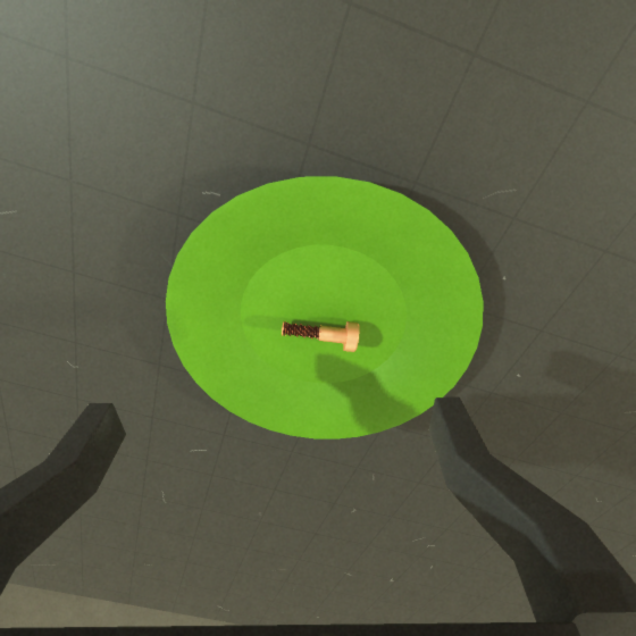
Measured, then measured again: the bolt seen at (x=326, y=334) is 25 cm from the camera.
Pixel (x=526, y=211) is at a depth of 22 cm.
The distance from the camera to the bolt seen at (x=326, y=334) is 25 cm.
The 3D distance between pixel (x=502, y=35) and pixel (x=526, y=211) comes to 8.7 cm.
